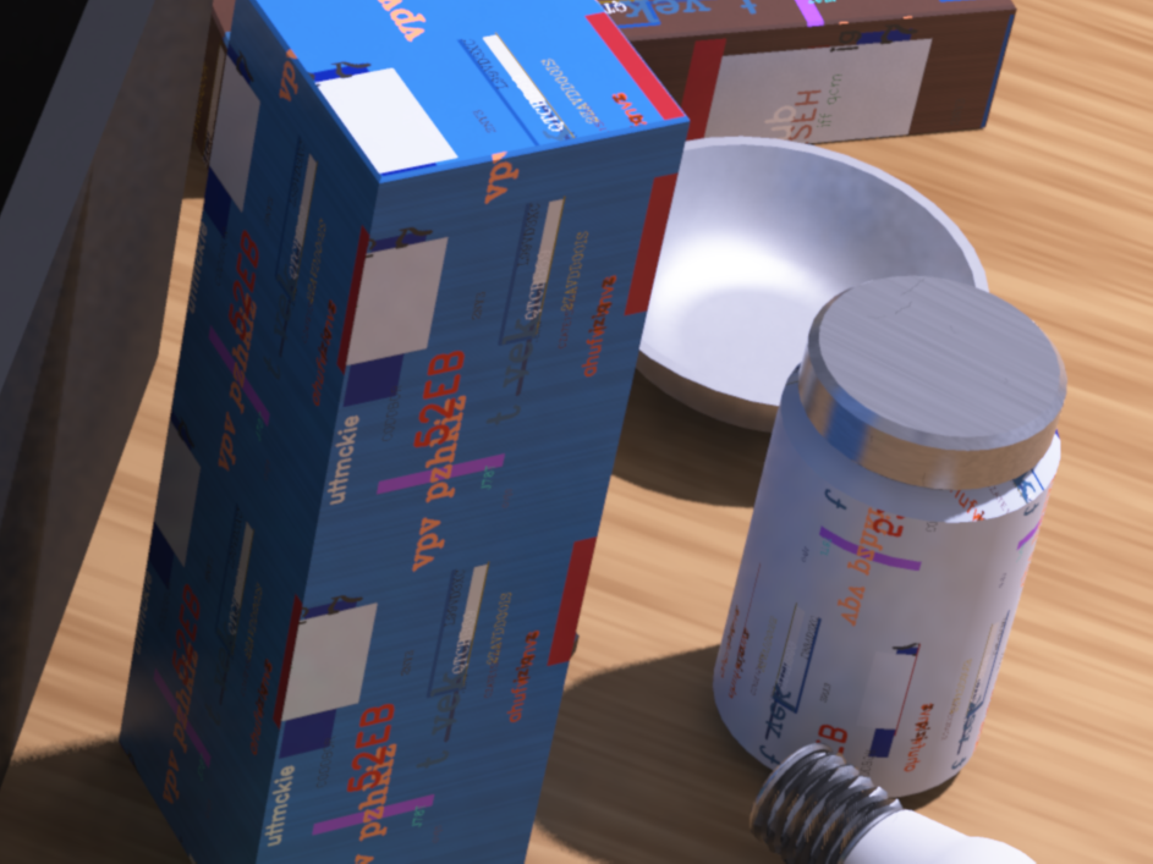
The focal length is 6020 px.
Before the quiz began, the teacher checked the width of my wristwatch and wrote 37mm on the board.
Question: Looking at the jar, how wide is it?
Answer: 60mm

